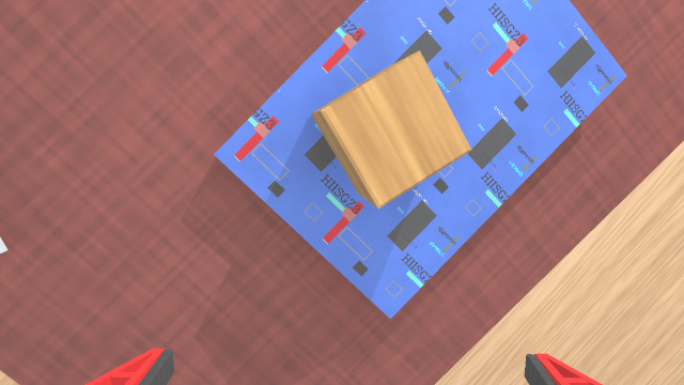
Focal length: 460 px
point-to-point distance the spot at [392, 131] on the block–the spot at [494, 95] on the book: 94 mm
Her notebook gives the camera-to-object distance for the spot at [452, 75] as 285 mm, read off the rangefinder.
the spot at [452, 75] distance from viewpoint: 285 mm
